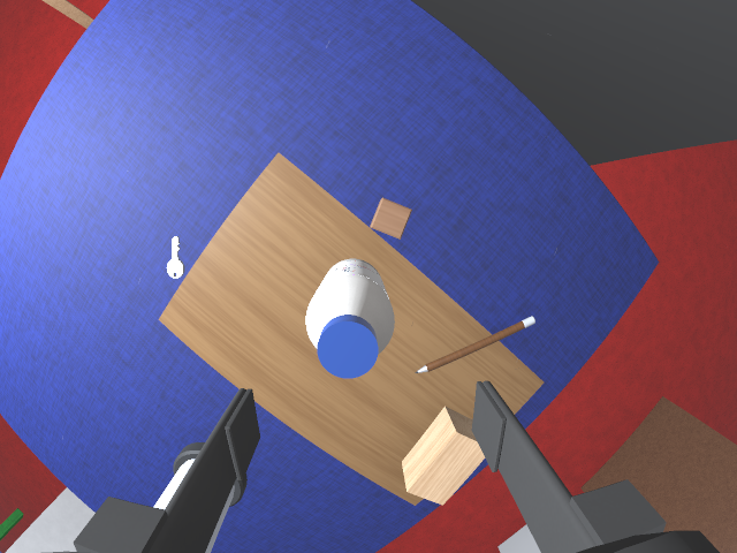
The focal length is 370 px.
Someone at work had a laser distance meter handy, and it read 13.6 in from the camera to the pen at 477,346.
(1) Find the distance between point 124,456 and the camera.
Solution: 14.5 in.
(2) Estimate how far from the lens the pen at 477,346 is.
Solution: 13.6 in.
